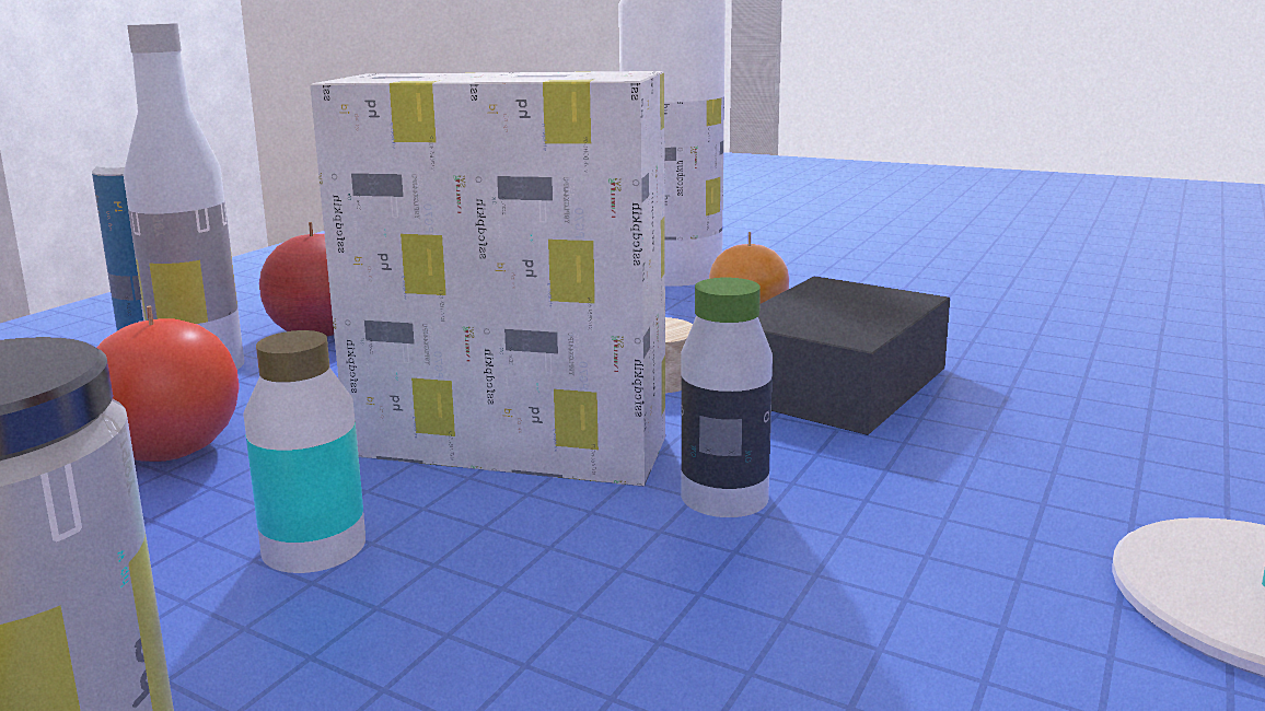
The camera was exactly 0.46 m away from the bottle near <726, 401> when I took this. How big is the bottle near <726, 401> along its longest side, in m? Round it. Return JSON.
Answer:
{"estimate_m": 0.11}
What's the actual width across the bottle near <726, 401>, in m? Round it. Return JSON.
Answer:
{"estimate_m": 0.04}
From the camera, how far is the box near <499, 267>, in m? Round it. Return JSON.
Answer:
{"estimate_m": 0.5}
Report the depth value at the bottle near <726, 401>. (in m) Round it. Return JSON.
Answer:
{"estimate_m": 0.46}
